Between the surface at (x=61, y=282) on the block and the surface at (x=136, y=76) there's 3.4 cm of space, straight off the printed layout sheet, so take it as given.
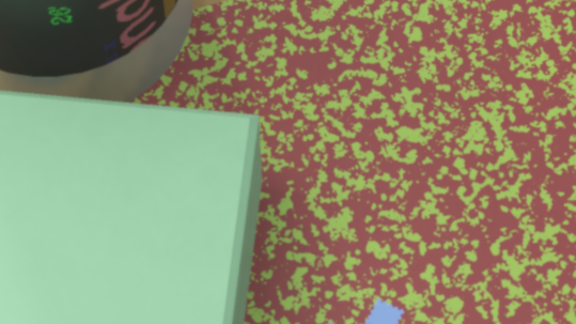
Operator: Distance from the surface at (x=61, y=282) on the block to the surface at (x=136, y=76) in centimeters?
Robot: 3.4cm
